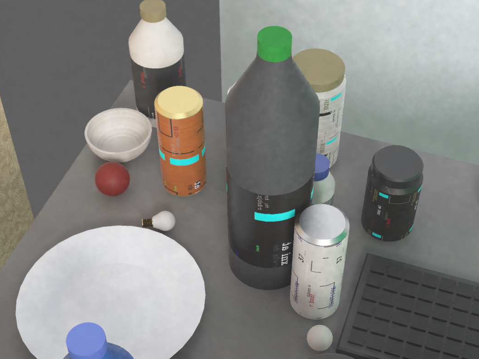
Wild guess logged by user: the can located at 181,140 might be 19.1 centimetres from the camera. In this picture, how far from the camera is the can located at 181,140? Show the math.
Physical size ~ 5.1 cm
Endpoints: (158, 142), (204, 139)
Size in pixels = sqrt((204 - 158)**2 + (142 - 139)**2) = 46 px
Focal length ~ 870 px
Depth = focal length * physical size / size in pixels = 870 * 5.1 / 46 = 96.5 cm
